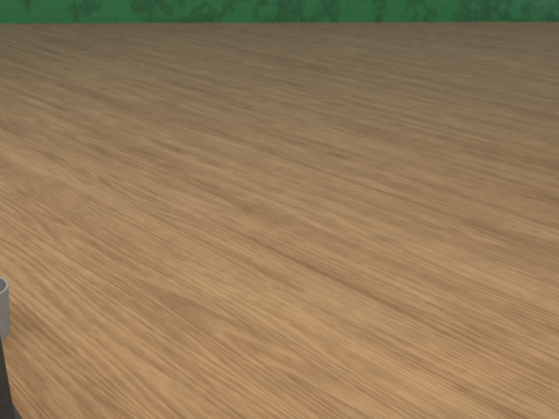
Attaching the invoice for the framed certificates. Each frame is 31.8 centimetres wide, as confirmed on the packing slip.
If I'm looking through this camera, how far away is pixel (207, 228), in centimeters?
130 centimetres from the camera.
